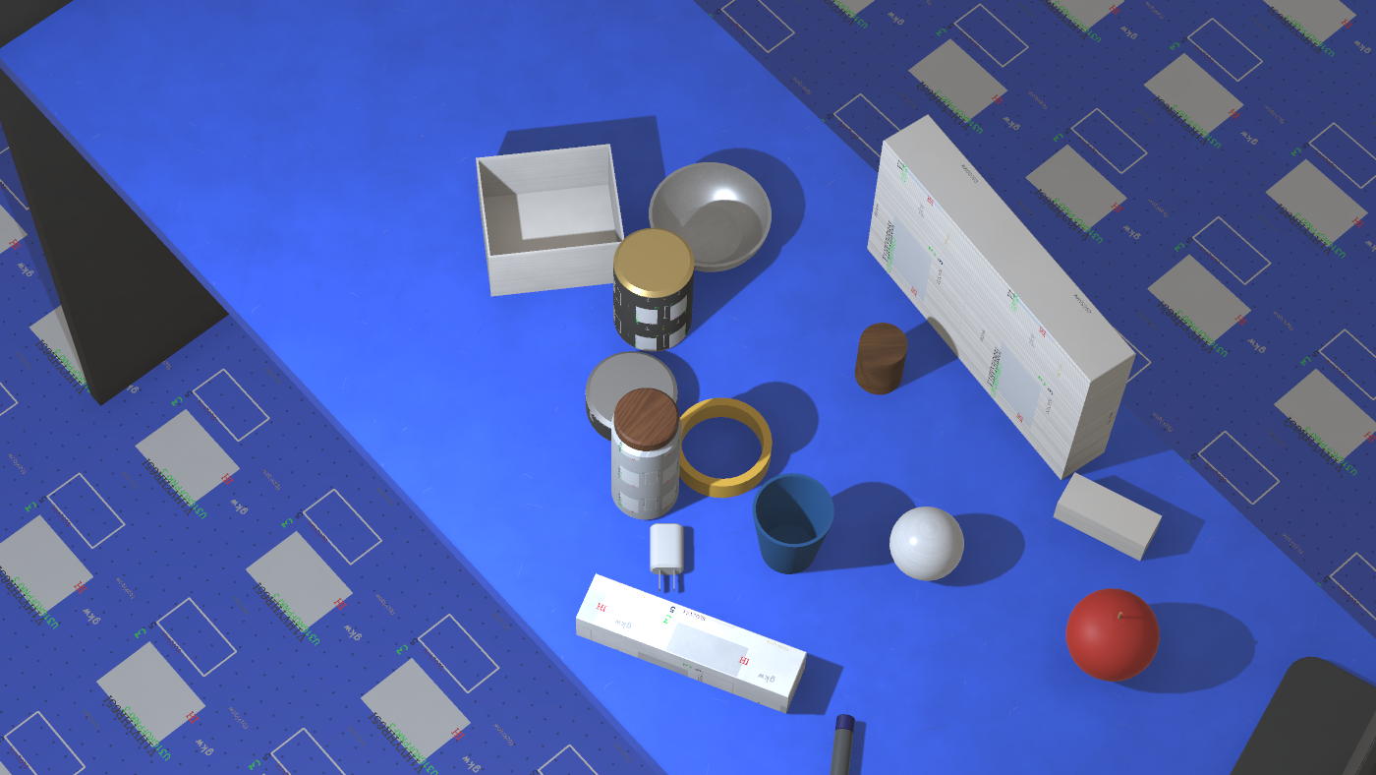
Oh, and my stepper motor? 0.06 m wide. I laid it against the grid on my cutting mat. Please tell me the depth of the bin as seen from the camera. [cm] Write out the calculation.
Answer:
True size ≈ 13.2 cm
Edge pixels: (483, 227), (619, 212)
Size in the image = √((619 - 483)² + (227 - 212)²) = 137 px
Focal length ≈ 2960 px
Distance from the camera = focal length × true size / size in the image = 2960 × 13.2 / 137 = 285.2 cm
